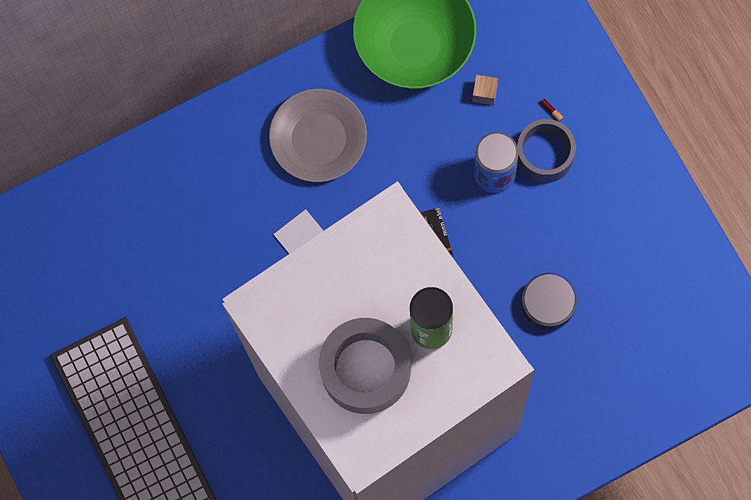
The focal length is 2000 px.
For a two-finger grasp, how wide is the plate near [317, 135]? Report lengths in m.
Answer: 0.15
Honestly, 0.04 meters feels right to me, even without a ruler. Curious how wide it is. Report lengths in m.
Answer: 0.15
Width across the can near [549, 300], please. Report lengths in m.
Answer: 0.08
